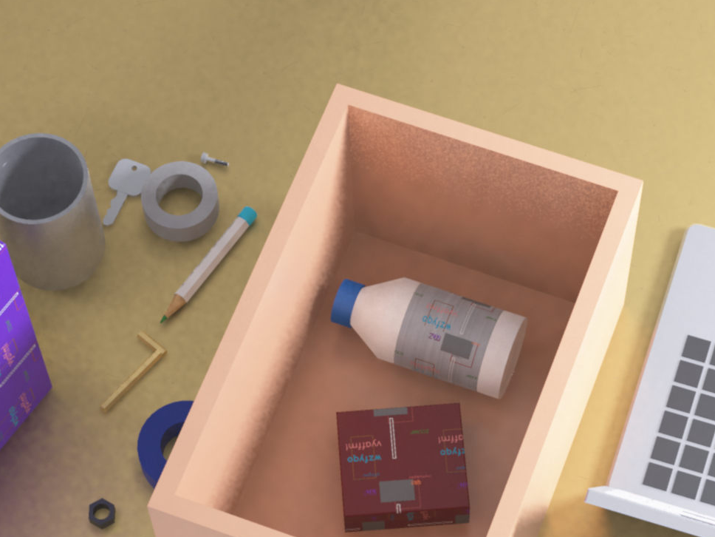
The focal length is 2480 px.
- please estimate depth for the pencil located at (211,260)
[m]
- It's about 1.67 meters away.
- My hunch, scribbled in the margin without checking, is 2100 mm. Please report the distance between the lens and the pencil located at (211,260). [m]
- It's roughly 1.67 meters from the lens.
